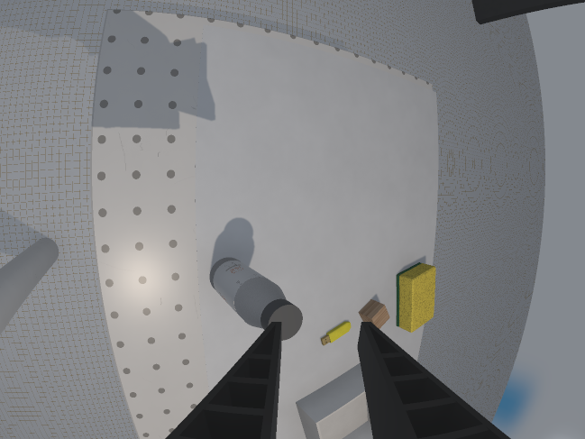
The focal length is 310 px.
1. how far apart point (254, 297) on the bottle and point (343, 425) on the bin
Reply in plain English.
Measured point to point, point (254, 297) on the bottle and point (343, 425) on the bin are 41.2 cm apart.
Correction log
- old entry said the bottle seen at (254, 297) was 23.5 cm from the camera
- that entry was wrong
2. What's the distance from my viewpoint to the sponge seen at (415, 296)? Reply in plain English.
In camera coordinates, the sponge seen at (415, 296) has a depth of 46.4 cm.
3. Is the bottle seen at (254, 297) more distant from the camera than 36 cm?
no
